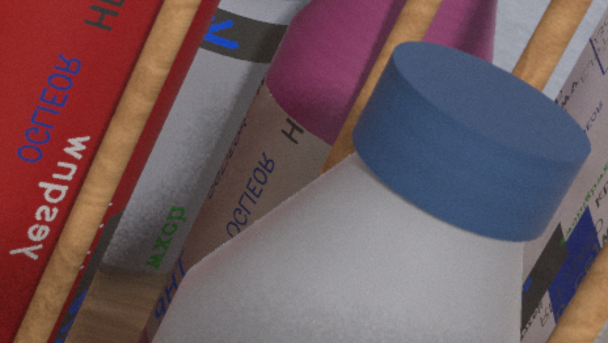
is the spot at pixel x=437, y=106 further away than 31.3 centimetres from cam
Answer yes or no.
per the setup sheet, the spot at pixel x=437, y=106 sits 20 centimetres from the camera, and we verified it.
no
